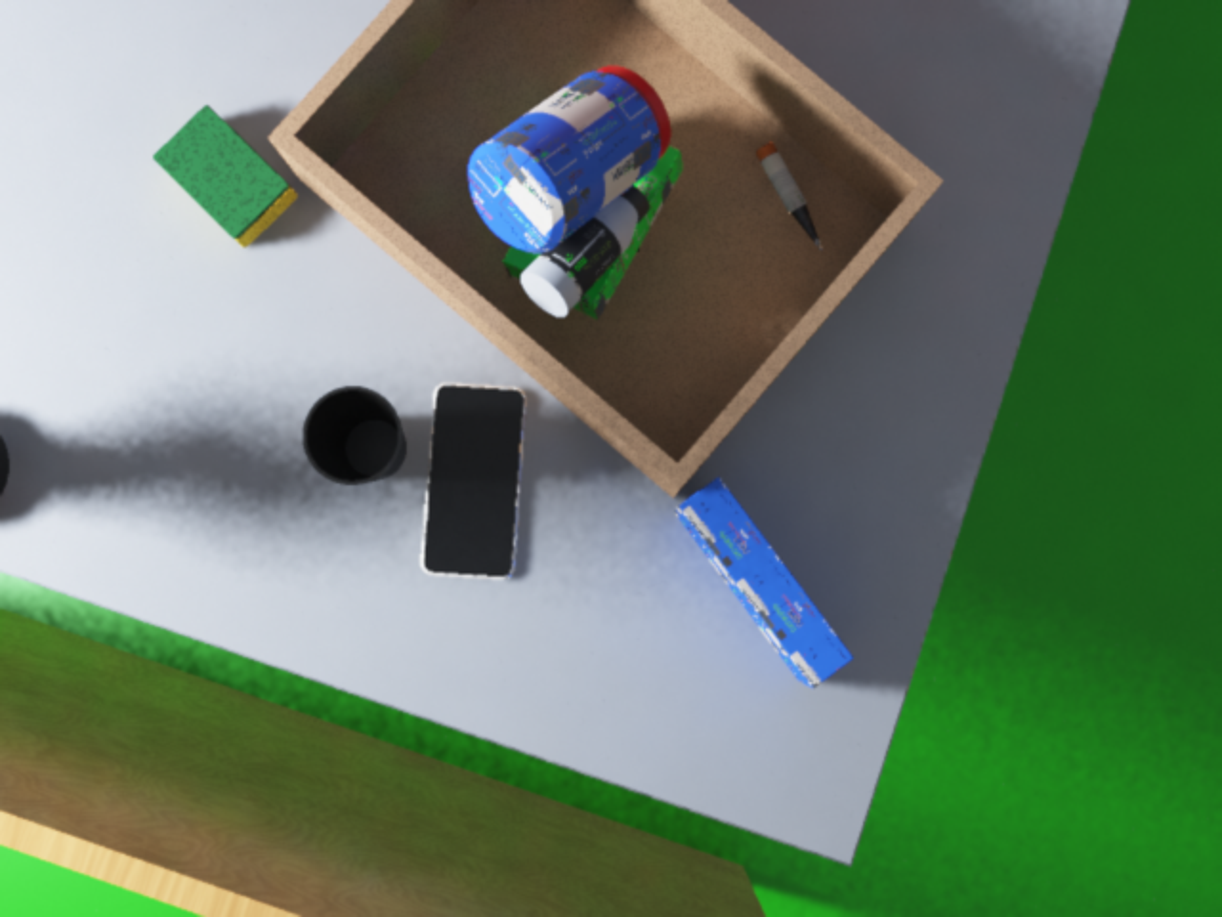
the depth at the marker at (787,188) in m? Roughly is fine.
1.25 m

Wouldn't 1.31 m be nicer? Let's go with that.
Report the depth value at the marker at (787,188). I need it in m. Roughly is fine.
1.25 m

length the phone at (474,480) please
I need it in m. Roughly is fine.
0.15 m

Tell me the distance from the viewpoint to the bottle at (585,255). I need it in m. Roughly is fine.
1.13 m

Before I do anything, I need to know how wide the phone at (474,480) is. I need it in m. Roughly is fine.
0.07 m

